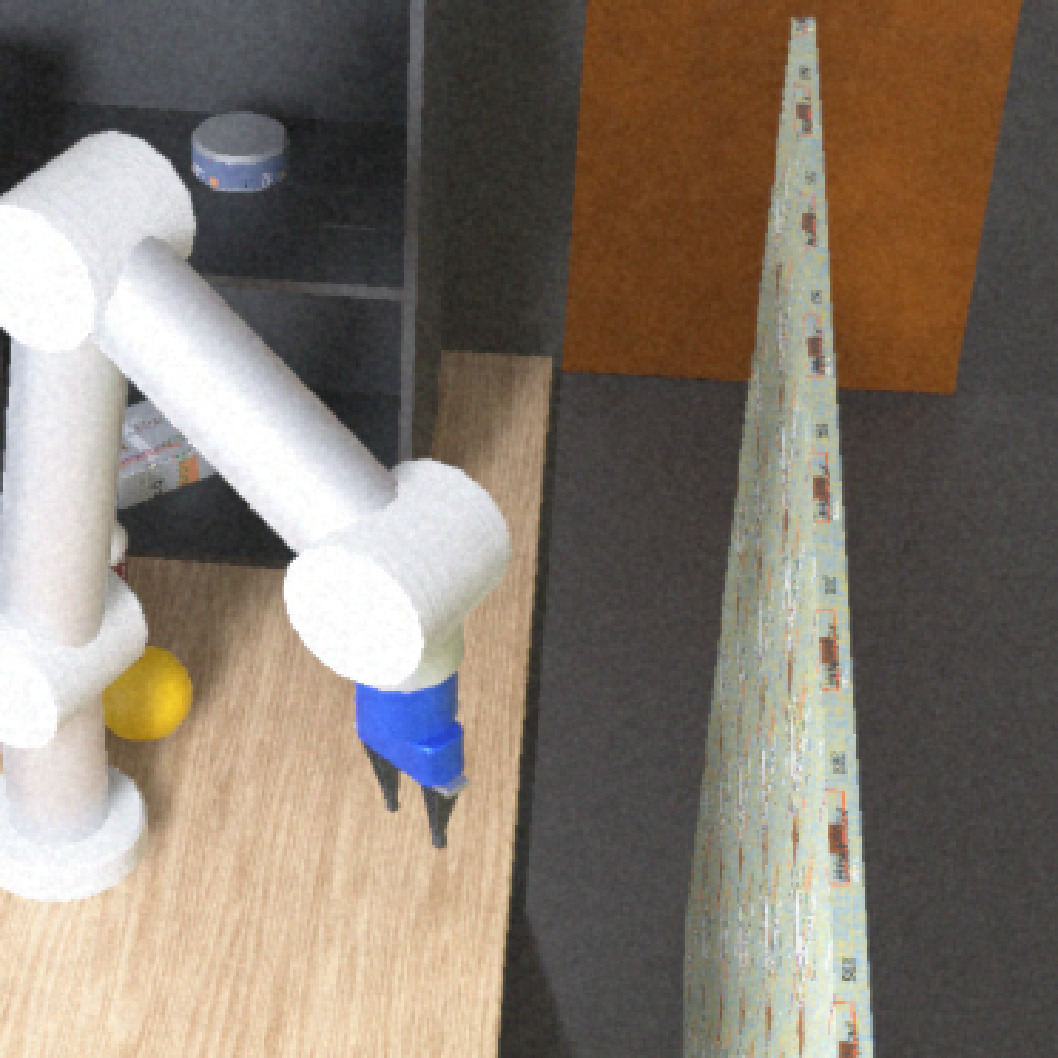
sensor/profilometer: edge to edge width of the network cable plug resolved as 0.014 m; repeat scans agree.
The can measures 0.08 m across.
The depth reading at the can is 2.44 m.
